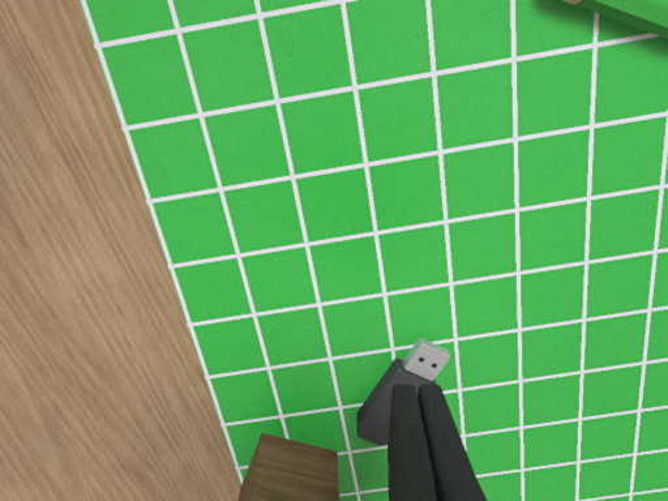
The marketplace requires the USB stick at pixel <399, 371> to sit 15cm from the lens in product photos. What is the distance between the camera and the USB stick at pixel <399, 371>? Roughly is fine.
17cm

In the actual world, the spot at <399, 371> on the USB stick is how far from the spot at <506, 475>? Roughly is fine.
8cm

